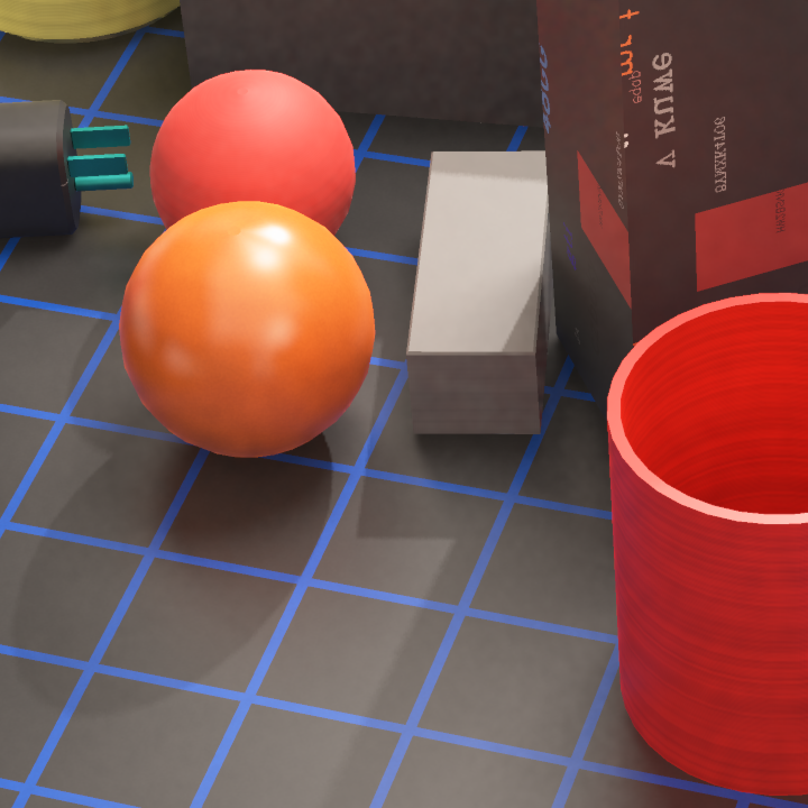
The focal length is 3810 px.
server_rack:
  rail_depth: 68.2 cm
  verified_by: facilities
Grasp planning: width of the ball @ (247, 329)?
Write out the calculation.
Depth ~ 98.4 cm
Edges: (133, 272), (361, 386)
Apparent size = sqrt((361 - 133)**2 + (386 - 272)**2) = 255 px
Actual size = depth * apparent size / focal length = 98.4 * 255 / 3810 = 6.6 cm
